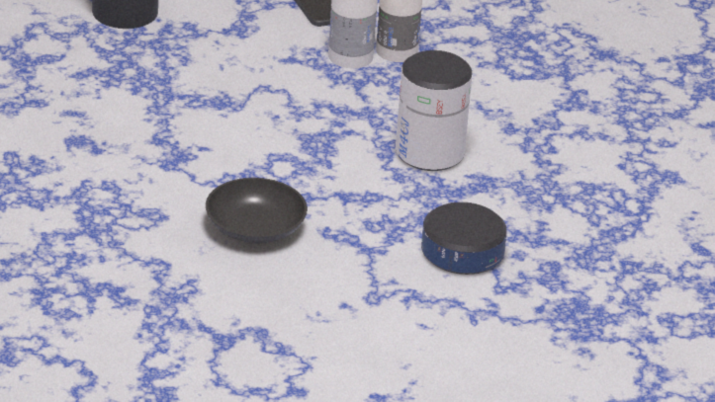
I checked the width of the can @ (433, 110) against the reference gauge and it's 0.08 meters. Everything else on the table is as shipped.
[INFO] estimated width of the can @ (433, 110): 0.08 meters
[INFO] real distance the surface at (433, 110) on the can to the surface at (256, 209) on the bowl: 0.24 meters
